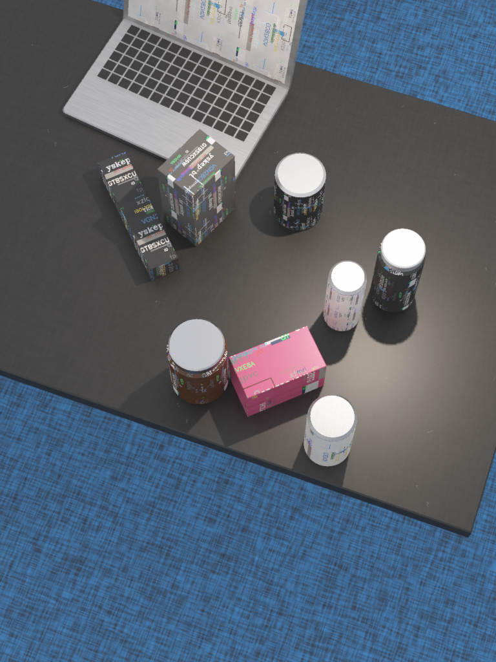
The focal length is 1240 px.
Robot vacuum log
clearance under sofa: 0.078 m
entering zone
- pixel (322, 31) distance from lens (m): 3.05
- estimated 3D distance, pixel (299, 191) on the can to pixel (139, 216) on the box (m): 0.25
